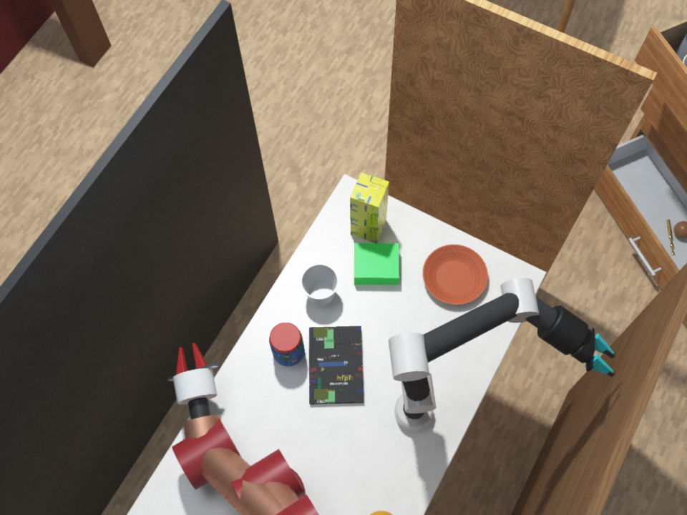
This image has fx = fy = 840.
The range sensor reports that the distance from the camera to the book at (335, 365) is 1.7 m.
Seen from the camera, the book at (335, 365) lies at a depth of 1.7 m.
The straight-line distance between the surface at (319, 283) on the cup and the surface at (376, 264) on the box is 0.13 m.
